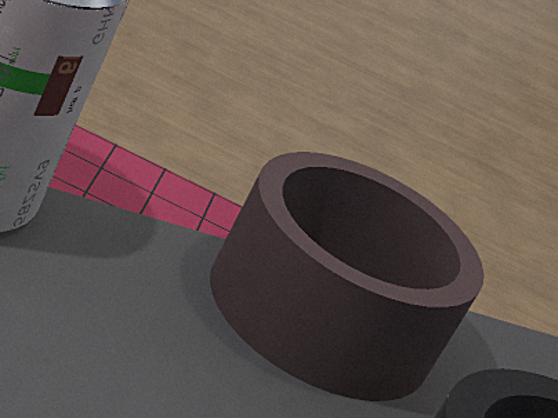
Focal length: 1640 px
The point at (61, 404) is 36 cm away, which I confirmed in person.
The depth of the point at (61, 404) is 36 cm.
